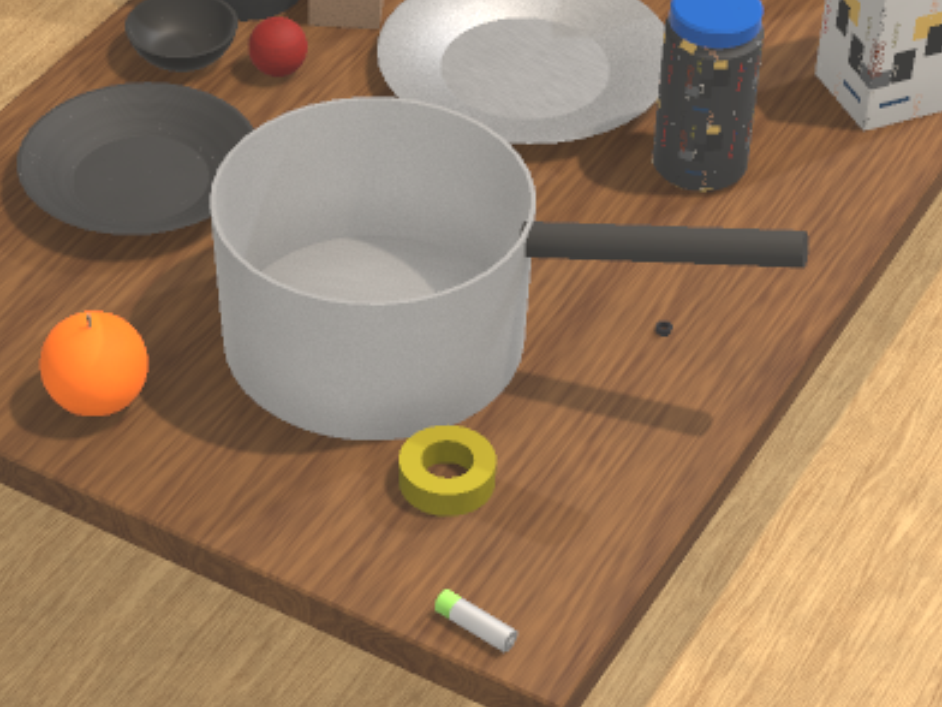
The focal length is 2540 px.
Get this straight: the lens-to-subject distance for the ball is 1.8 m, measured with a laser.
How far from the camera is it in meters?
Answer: 1.8 m
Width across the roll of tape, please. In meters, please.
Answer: 0.06 m
